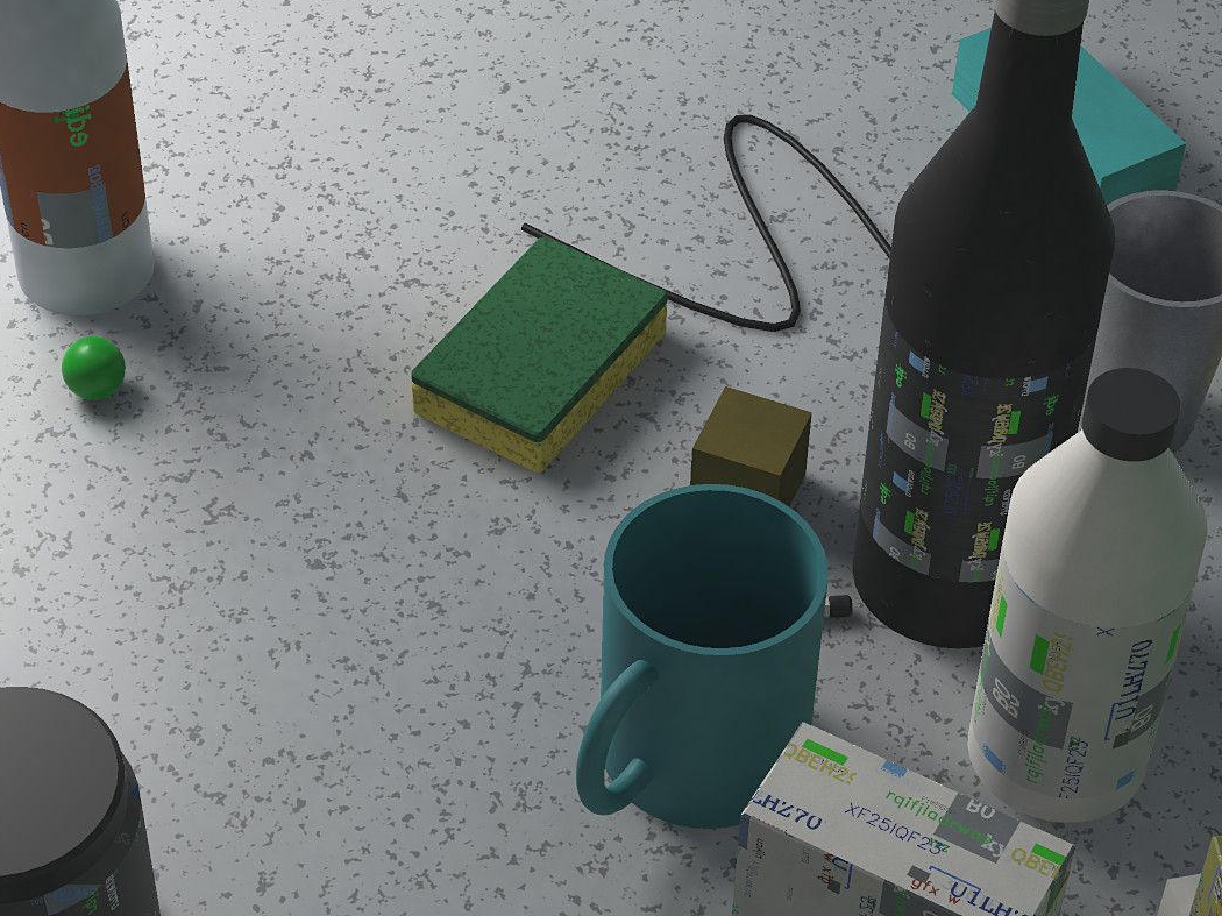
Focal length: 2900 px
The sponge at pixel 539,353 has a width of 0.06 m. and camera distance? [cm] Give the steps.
Real span ≈ 6.0 cm (given)
Edge pixels: (480, 299), (600, 405)
Span in the image = √((600 - 480)² + (405 - 299)²) = 160 px
Depth = focal length × real span / span in the image = 2900 × 6.0 / 160 = 108.8 cm
